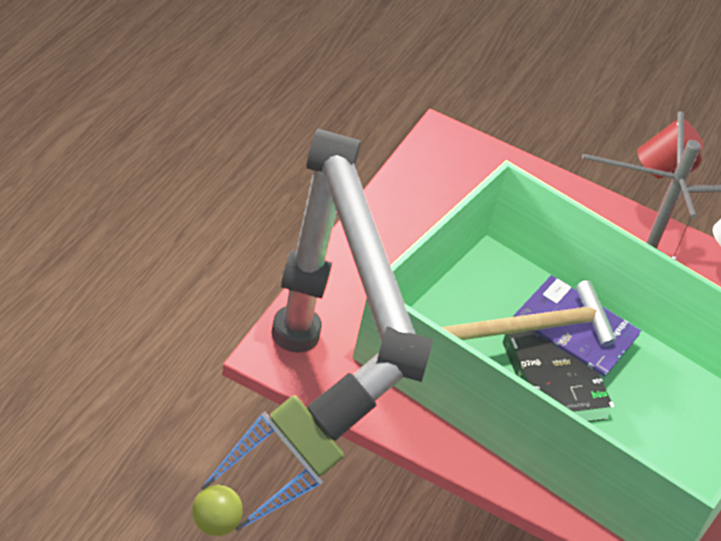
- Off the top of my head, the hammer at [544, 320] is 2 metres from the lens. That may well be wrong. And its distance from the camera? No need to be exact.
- 2.4 metres
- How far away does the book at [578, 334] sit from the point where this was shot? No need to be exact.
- 2.4 metres
